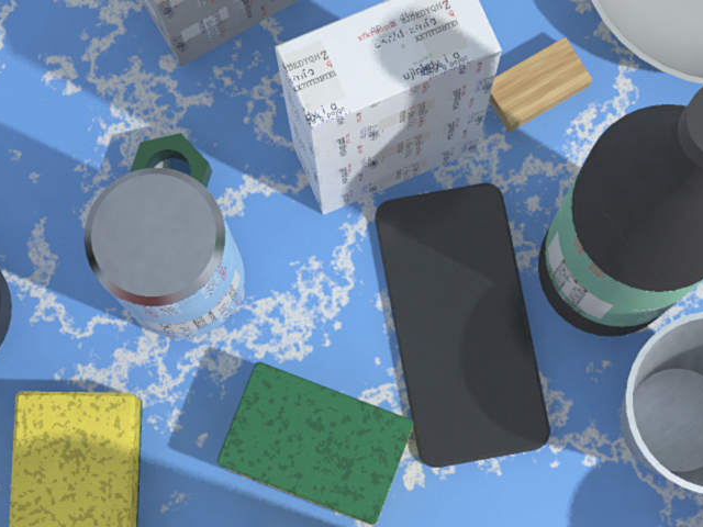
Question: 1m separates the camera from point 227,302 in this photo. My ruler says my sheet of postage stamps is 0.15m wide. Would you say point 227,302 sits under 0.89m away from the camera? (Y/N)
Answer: N

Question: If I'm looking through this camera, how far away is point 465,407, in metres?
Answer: approximately 1.021m

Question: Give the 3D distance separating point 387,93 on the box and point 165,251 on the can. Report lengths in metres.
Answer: approximately 0.157m

